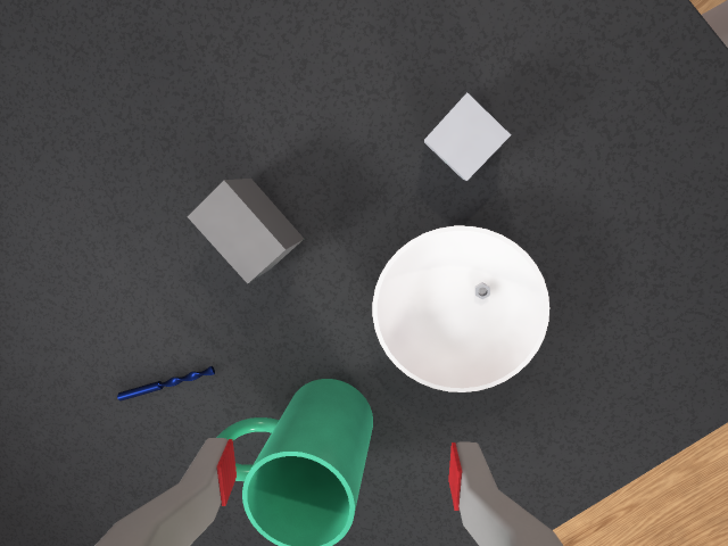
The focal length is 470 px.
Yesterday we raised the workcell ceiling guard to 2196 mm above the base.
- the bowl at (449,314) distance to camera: 328 mm
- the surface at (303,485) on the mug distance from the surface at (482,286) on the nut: 188 mm
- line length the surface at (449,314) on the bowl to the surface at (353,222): 94 mm
